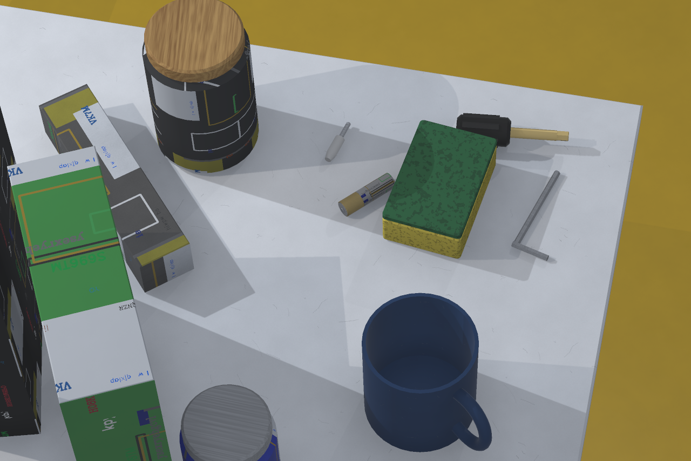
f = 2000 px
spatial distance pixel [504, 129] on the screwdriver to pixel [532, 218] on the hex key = 0.08 m
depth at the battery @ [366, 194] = 1.66 m
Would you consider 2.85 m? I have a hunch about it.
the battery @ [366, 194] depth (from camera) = 1.66 m
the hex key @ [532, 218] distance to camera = 1.65 m
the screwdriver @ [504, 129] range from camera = 1.68 m
